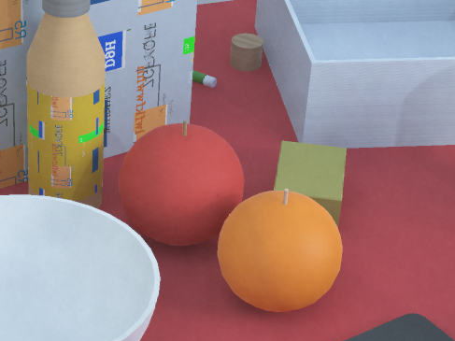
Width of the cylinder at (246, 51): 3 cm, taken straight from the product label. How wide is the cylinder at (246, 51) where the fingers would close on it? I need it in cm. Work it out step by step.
Real size = 3.0 cm (given)
No estimate is needed, so the answer is 3.0 cm.
